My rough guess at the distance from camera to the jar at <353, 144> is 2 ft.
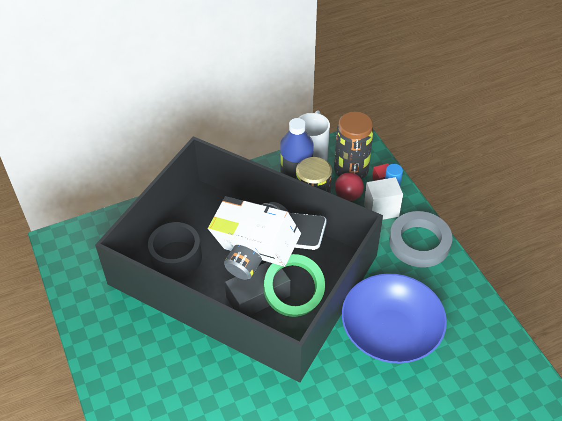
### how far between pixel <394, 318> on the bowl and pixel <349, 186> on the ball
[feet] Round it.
1

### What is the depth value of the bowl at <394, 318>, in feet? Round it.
4

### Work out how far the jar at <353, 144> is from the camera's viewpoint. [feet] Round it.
5

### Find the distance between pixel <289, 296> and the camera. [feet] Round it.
5

